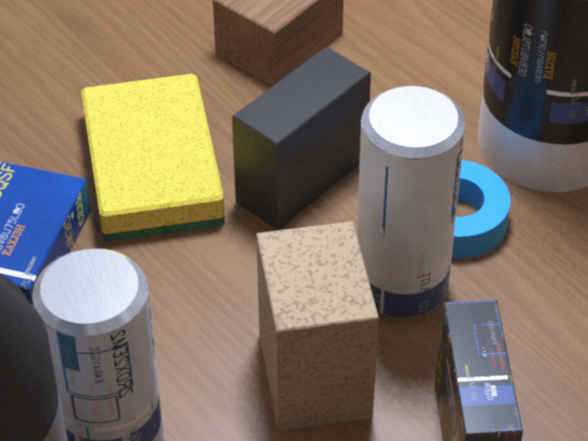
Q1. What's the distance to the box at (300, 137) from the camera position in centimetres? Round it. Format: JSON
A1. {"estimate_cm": 90}

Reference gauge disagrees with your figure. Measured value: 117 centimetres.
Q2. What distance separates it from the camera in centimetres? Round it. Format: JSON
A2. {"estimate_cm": 117}

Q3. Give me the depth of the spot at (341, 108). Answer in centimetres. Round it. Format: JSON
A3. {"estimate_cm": 120}

